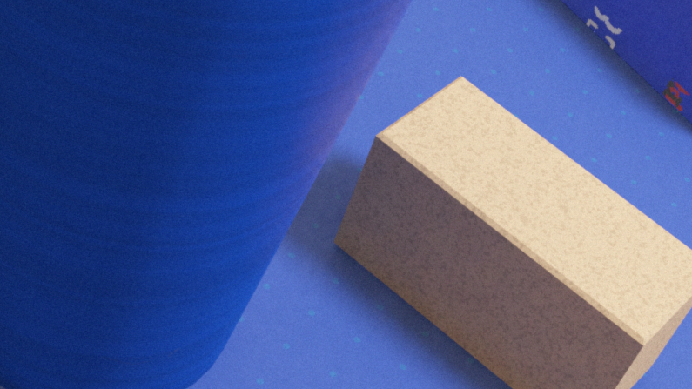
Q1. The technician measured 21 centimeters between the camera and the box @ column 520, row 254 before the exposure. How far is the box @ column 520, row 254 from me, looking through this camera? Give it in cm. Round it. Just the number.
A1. 21

